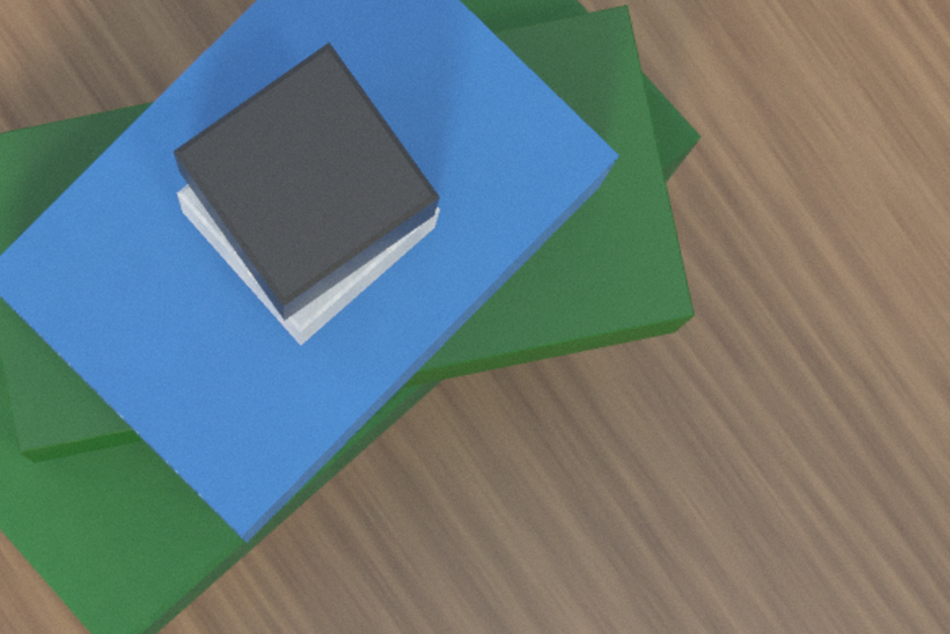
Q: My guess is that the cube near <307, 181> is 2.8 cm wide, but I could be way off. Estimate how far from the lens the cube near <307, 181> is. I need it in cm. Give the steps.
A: Real size ≈ 3.0 cm
Endpoints: (227, 237), (387, 124)
Size in pixels = √((387 - 227)² + (237 - 124)²) = 196 px
Focal length ≈ 4020 px
Depth = focal length · real size / size in pixels = 4020 · 3.0 / 196 = 61.5 cm
